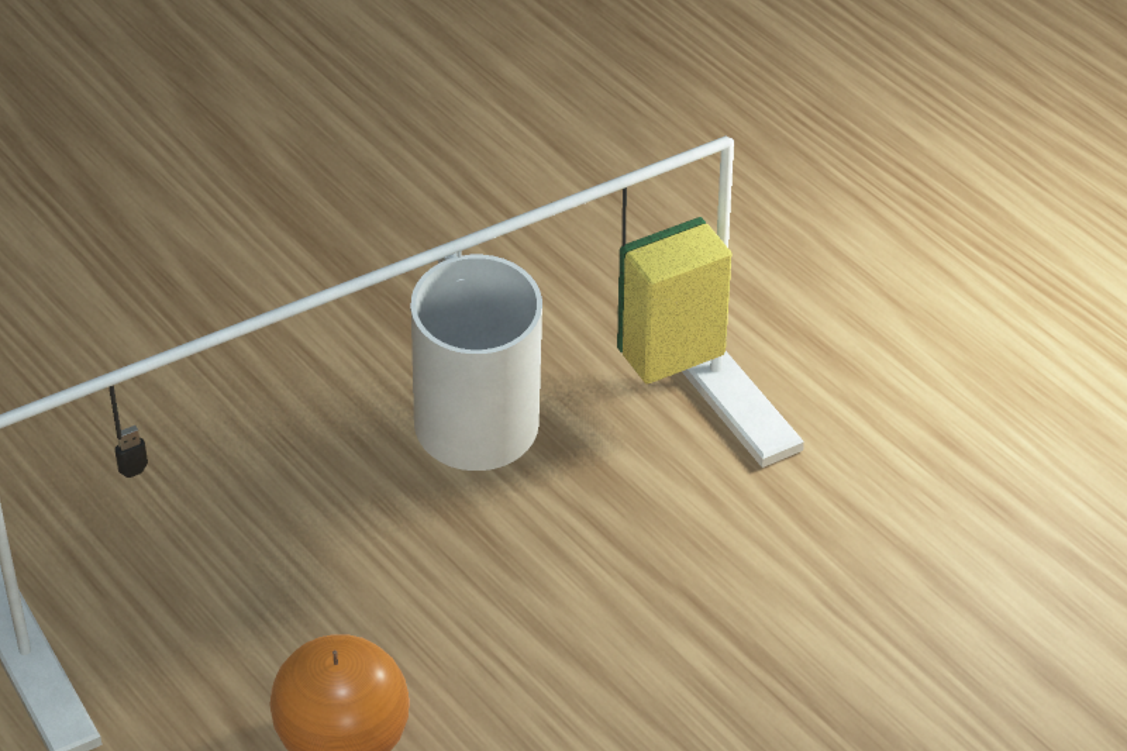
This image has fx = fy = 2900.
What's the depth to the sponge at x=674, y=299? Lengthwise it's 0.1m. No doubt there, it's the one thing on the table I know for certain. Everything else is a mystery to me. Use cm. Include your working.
Actual size: about 10.0 cm (as stated)
Opposite edges: (672, 374), (675, 225)
Size in pixels = sqrt((675 - 672)^2 + (374 - 225)^2) = 149 px
Depth = focal length * actual size / size in pixels = 2900 * 10.0 / 149 = 194.6 cm
